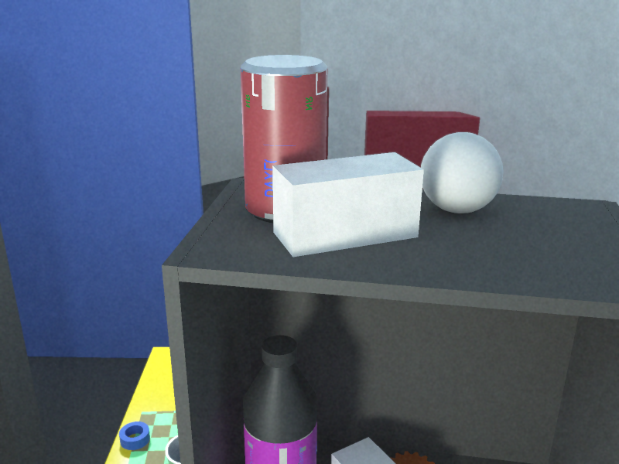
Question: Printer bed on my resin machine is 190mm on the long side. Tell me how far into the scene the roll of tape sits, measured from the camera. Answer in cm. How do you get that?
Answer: True size ≈ 5.3 cm
Endpoints: (119, 435), (149, 435)
Size in pixels = 149 - 119 = 30 px
Focal length ≈ 650 px
Distance from the camera = focal length * true size / size in pixels = 650 * 5.3 / 30 = 114.8 cm
